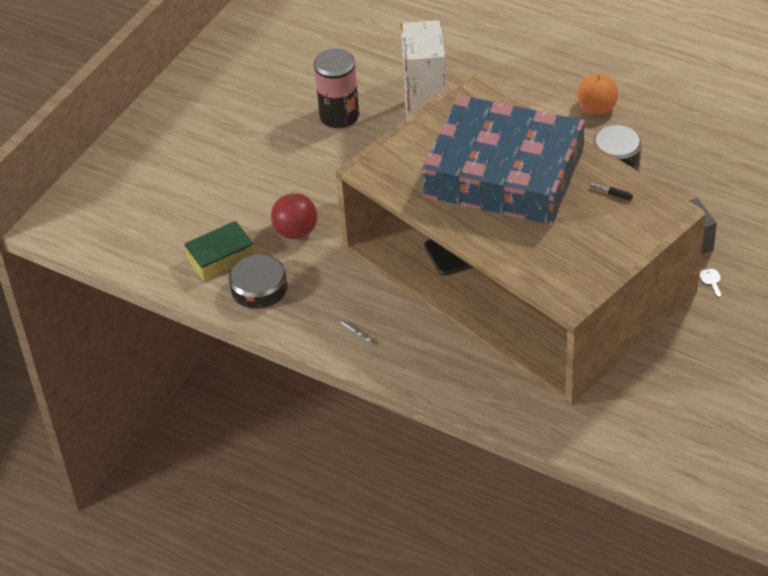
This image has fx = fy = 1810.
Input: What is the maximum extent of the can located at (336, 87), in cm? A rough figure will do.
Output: around 13 cm
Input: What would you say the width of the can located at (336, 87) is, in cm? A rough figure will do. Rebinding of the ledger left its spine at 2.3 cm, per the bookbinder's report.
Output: around 6 cm
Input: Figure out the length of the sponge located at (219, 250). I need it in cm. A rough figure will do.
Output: around 9 cm
